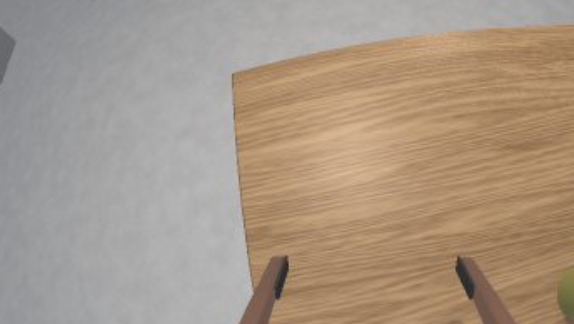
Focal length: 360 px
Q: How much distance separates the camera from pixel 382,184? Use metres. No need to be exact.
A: 0.24 m
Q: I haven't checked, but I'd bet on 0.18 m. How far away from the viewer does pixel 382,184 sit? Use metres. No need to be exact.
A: 0.24 m
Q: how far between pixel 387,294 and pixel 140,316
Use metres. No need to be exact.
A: 0.94 m
